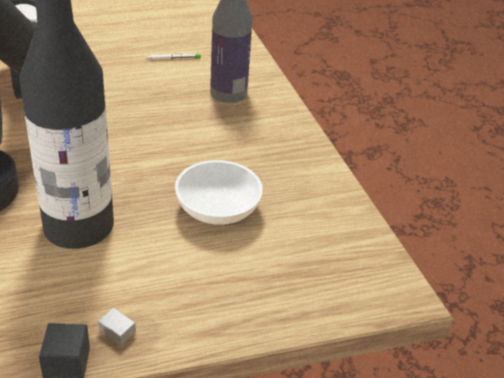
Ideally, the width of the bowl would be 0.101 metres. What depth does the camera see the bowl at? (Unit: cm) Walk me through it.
Physical size ≈ 9.4 cm
Opposite edges: (176, 192), (261, 192)
Size in the image = 261 - 176 = 85 px
Focal length ≈ 660 px
Depth = focal length × physical size / size in the image = 660 × 9.4 / 85 = 73.0 cm
